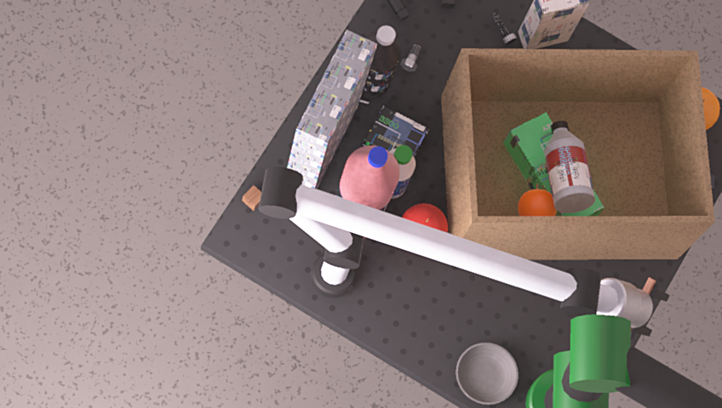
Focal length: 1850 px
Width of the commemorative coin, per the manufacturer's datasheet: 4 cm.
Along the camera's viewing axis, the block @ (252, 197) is 313 cm out.
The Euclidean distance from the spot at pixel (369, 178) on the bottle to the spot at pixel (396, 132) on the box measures 30 cm.
